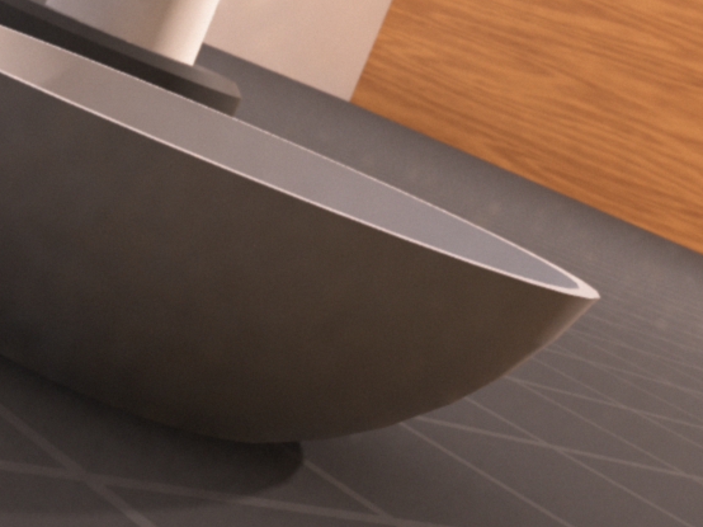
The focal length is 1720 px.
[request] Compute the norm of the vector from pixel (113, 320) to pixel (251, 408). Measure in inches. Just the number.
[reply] 0.9
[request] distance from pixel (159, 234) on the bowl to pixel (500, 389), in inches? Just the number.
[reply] 8.3
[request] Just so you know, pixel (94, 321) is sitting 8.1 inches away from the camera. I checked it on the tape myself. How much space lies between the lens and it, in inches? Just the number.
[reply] 8.1
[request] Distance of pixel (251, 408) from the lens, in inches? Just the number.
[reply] 8.6
